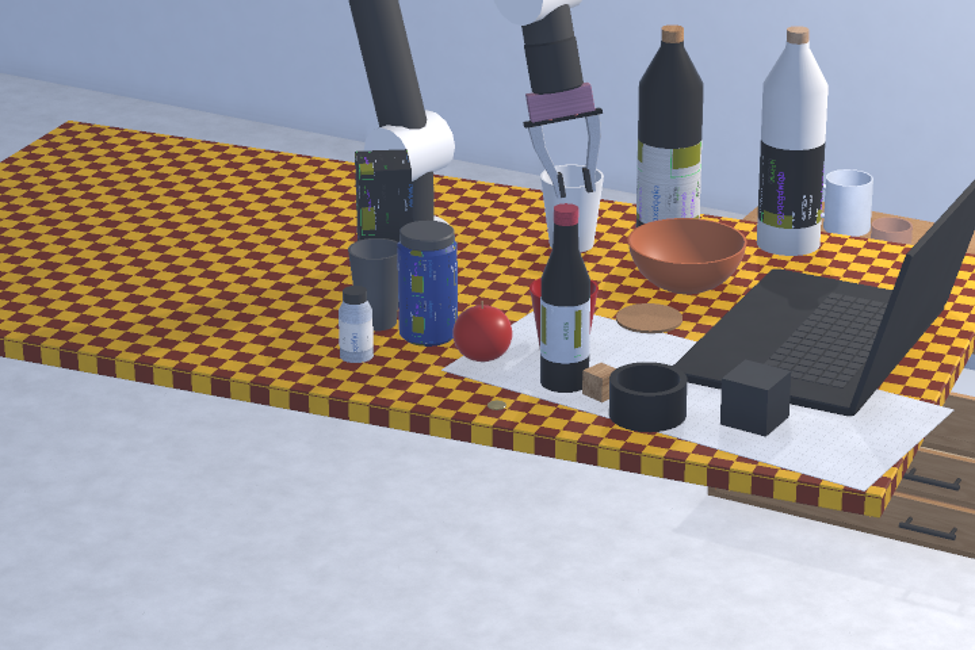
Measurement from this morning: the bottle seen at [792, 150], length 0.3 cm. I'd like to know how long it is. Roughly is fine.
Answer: Roughly 0.3 m. The 0.3 cm figure must have the wrong number or unit.
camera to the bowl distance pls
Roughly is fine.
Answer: 3.5 m.
